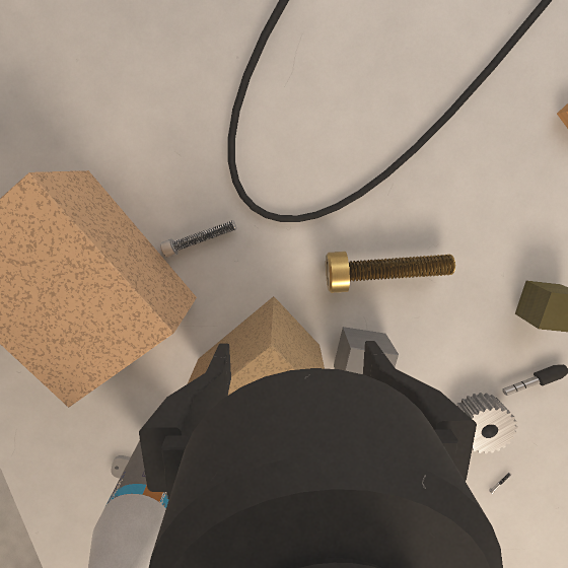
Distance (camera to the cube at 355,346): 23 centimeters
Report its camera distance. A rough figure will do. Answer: 23 centimeters
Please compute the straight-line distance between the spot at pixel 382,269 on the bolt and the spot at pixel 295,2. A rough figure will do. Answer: ~16 centimeters
